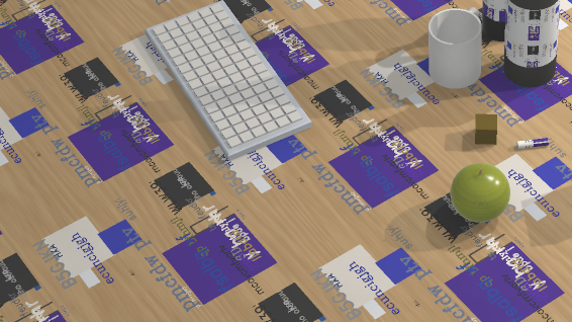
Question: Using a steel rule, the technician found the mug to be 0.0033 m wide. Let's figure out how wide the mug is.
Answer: 0.0033 m can't be right. It looks like about 0.07 m.

